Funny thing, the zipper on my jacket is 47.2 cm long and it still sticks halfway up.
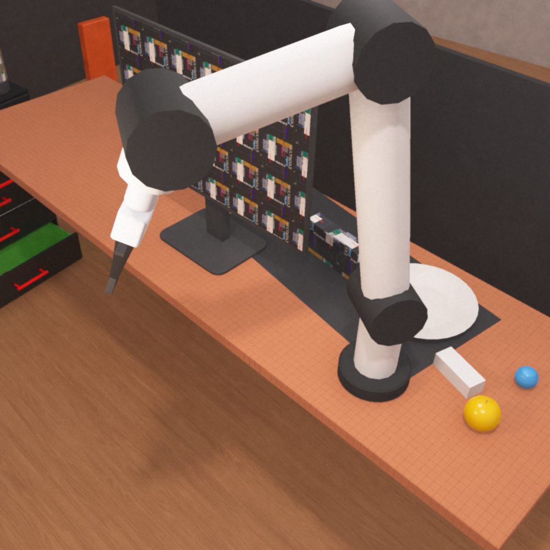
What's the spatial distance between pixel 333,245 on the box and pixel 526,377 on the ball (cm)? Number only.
49.2
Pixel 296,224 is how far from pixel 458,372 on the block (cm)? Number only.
42.5
